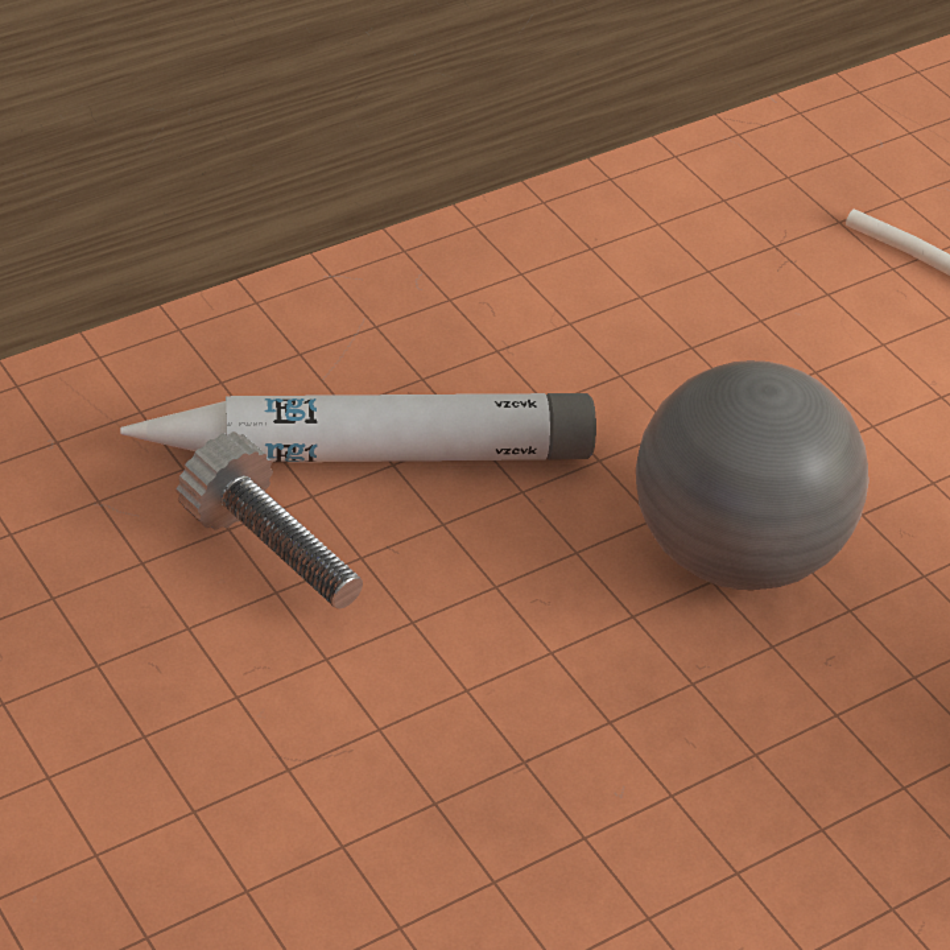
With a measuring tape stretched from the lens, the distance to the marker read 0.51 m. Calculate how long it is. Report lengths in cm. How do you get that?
Distance = 51.0 cm (as stated)
Edge pixels: (120, 430), (595, 425)
Size in the image = √((595 − 120)² + (430 − 425)²) = 475 px
Focal length ≈ 2250 px
Real size = distance × size in the image / focal length = 51.0 × 475 / 2250 = 10.8 cm
